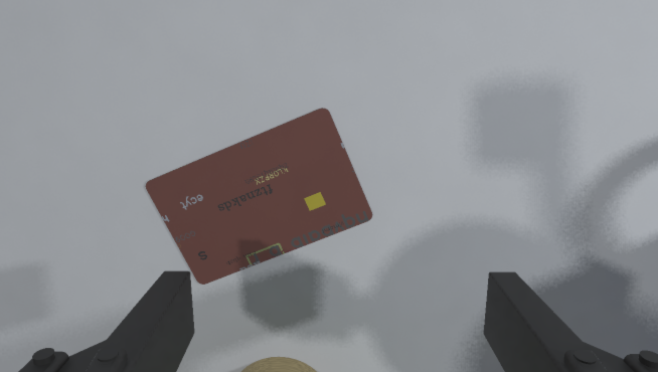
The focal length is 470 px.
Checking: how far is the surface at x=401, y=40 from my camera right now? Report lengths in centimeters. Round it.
18
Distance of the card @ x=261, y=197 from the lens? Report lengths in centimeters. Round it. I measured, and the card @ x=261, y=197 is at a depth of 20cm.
20
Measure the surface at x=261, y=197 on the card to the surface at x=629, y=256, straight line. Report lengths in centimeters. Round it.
16
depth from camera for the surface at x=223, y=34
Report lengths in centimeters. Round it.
18
